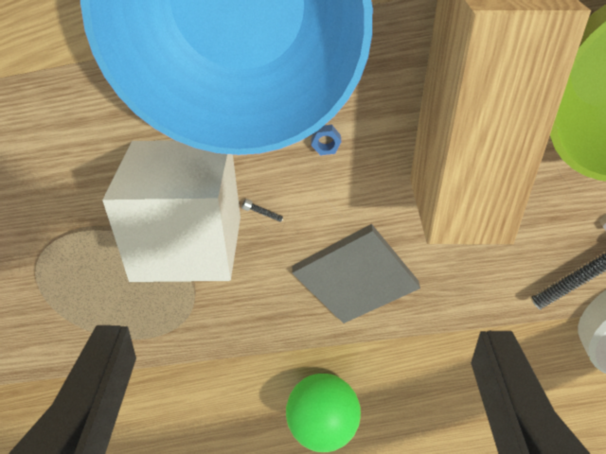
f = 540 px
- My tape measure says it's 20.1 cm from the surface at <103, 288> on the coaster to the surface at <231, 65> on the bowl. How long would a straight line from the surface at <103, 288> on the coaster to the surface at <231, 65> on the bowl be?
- 20.1 cm.
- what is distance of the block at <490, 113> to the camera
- Approx. 23.7 cm.
